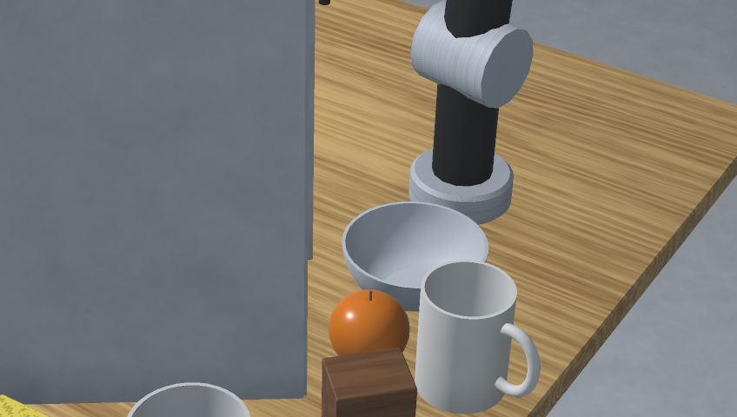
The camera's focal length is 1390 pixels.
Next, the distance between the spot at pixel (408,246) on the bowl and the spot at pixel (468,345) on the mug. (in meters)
0.221
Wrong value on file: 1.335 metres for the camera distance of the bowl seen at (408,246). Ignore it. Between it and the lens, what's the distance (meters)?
1.301
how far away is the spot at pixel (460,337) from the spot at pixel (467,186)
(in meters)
0.288
